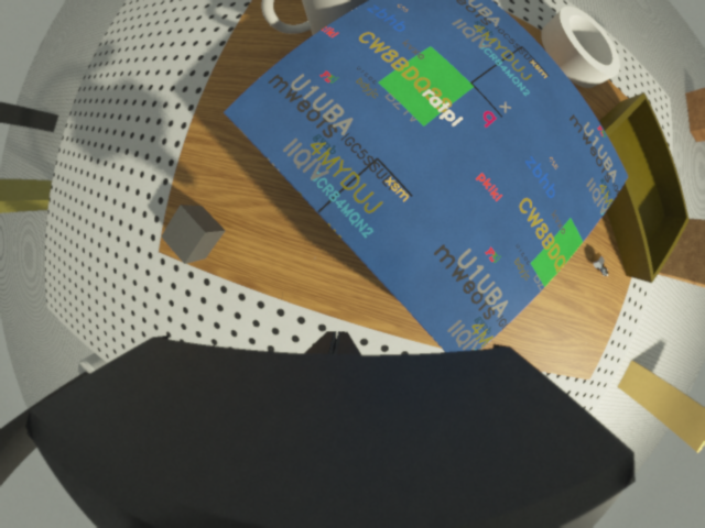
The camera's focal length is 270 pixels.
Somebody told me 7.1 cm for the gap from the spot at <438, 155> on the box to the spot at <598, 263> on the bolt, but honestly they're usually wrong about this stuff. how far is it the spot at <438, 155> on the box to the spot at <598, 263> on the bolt About 26.2 cm.
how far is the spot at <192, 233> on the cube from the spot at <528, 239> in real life Looks like 27.2 cm.
